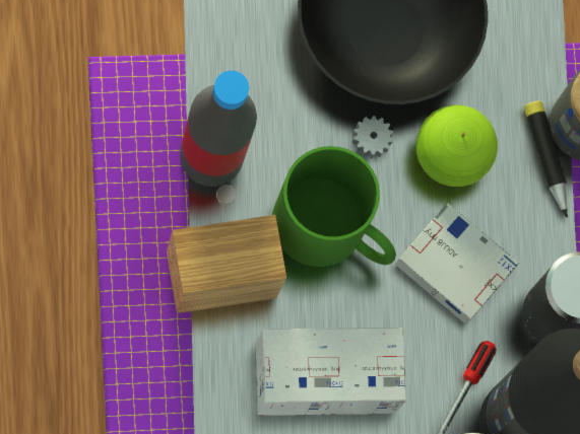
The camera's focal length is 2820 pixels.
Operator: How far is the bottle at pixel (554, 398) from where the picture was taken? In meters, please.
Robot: About 2.35 m
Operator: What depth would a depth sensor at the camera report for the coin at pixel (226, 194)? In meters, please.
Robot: About 2.63 m
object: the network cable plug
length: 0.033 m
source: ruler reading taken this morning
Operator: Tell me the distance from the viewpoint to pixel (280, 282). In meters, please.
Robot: About 2.54 m
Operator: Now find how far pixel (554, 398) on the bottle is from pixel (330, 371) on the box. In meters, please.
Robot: About 0.25 m
